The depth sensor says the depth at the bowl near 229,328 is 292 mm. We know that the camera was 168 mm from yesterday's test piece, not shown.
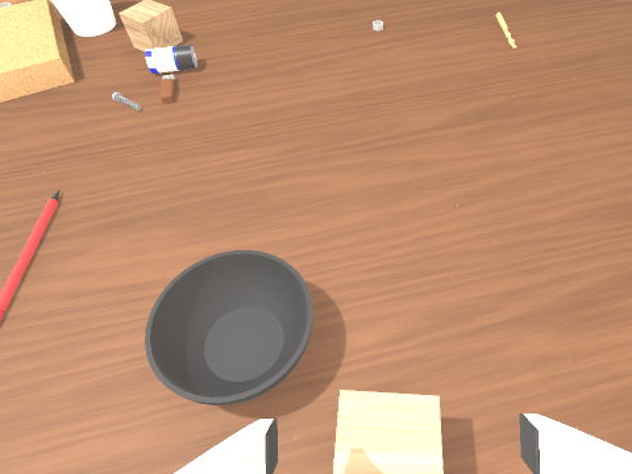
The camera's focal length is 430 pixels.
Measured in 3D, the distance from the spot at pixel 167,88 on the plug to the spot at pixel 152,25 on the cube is 94 mm.
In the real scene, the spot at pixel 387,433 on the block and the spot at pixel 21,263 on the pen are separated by 299 mm, point to point.
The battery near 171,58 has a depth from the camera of 476 mm.
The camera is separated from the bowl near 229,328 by 292 mm.
